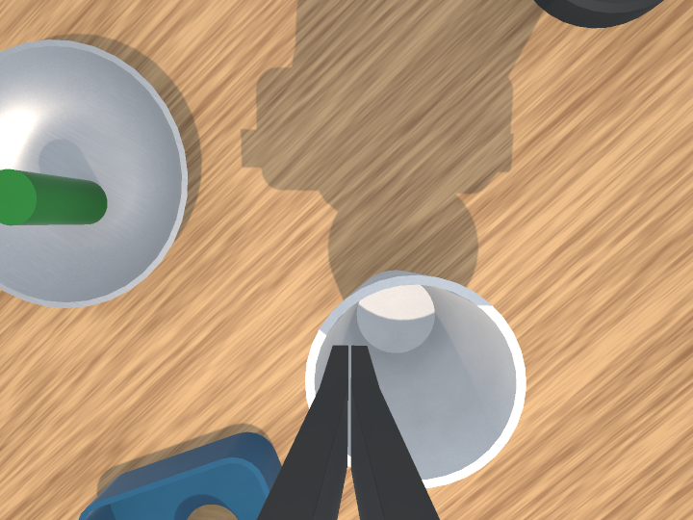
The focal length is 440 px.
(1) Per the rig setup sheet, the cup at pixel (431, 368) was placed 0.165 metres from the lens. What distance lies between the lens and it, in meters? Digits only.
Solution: 0.165
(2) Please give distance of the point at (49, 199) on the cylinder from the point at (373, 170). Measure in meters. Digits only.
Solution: 0.122
